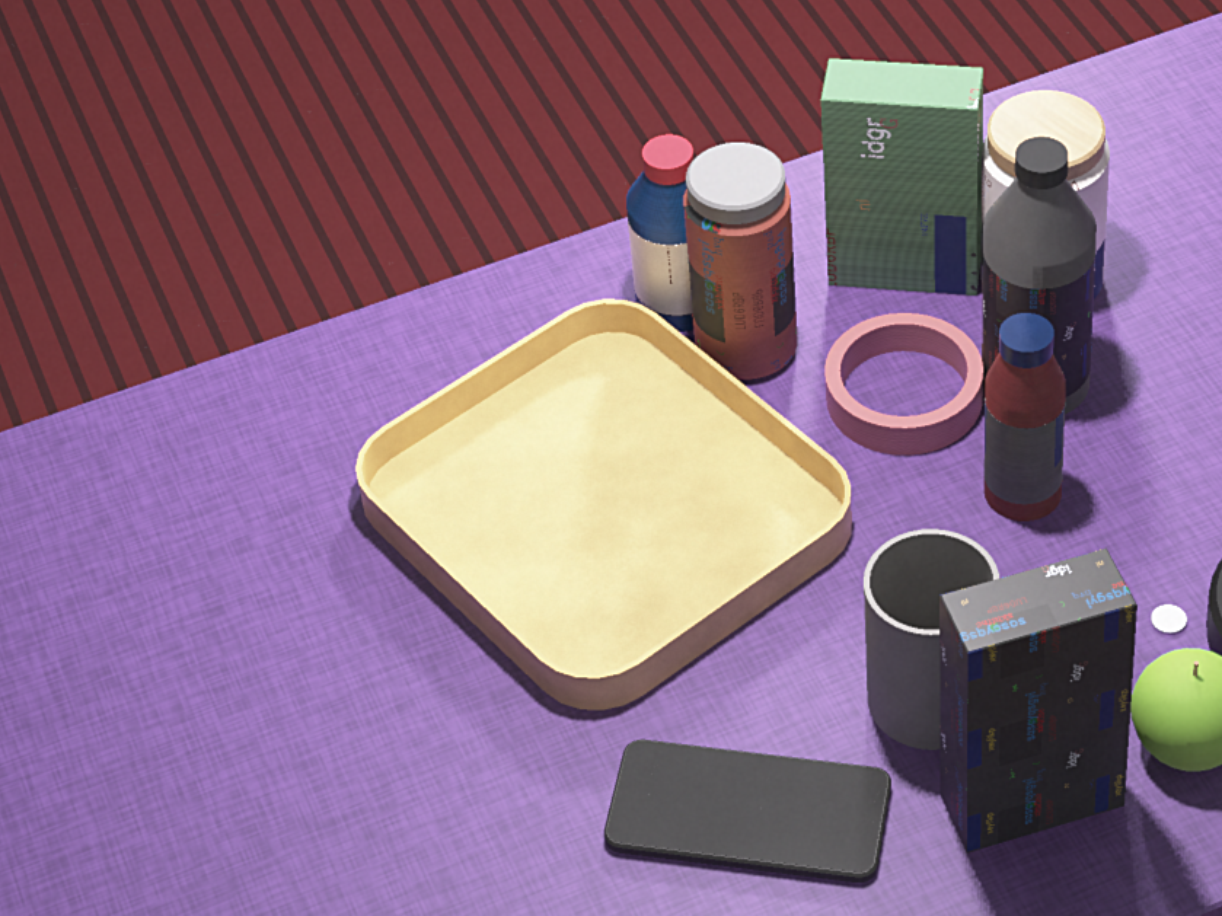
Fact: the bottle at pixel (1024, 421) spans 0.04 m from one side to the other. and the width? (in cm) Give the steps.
Physical size ≈ 4.0 cm (from the question)
So the width is 4.0 cm.
